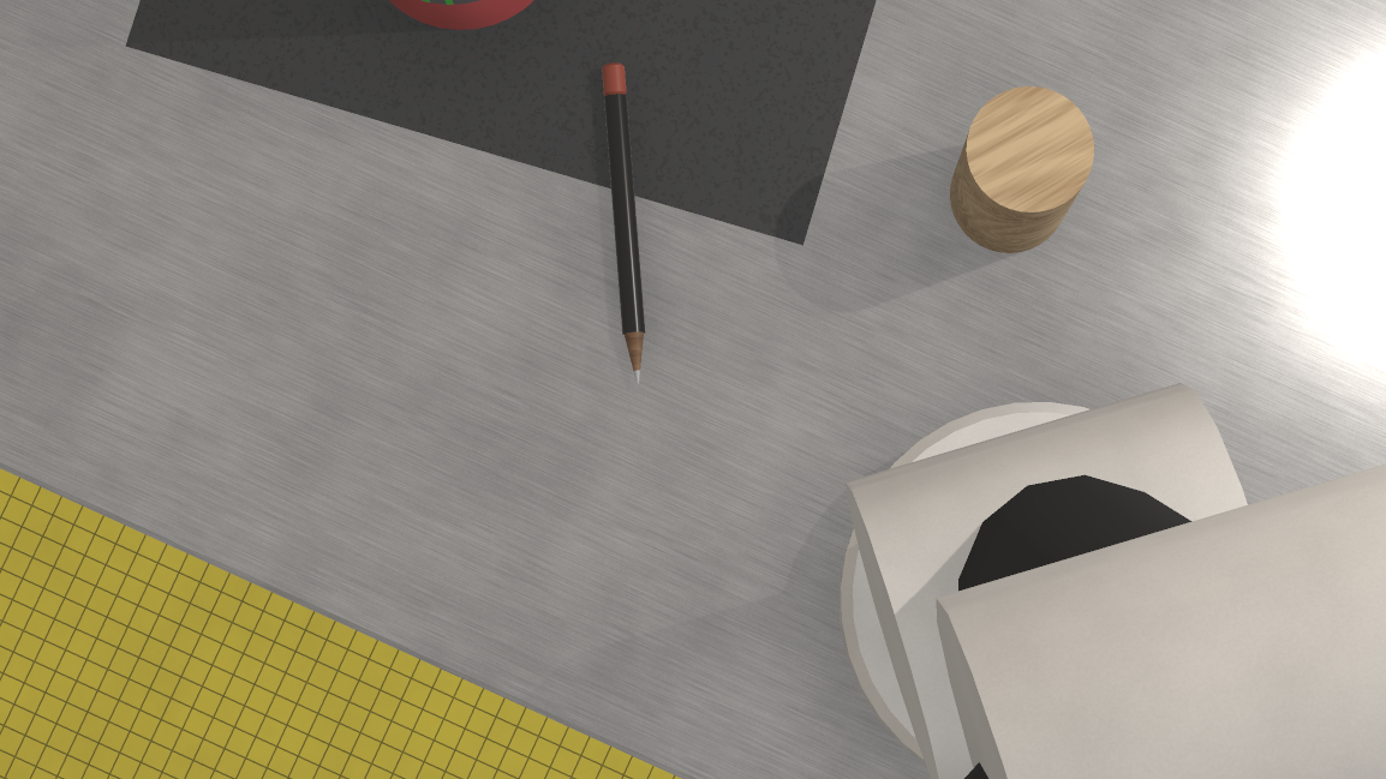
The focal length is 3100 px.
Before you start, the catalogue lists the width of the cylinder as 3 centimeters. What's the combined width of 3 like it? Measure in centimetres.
That comes to 9 centimeters.
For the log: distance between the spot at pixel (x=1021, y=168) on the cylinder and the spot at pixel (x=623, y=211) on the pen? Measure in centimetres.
From the spot at pixel (x=1021, y=168) on the cylinder to the spot at pixel (x=623, y=211) on the pen it is 11 centimeters.
